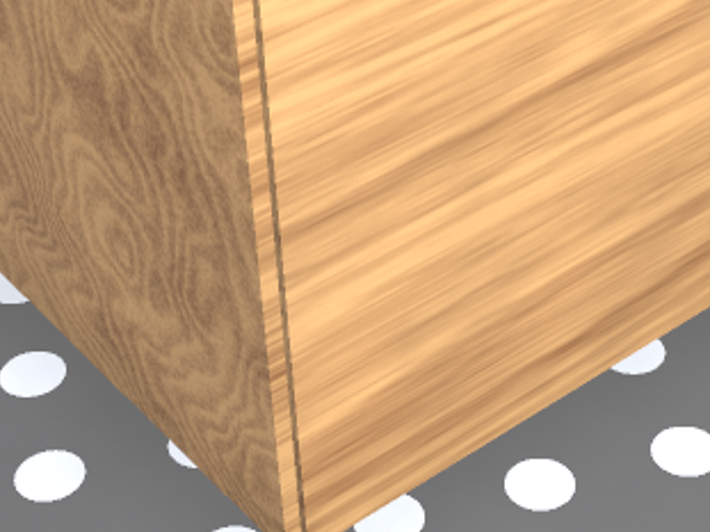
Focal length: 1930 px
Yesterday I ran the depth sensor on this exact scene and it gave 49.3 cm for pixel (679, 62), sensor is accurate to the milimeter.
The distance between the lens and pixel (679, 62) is 49.3 cm.
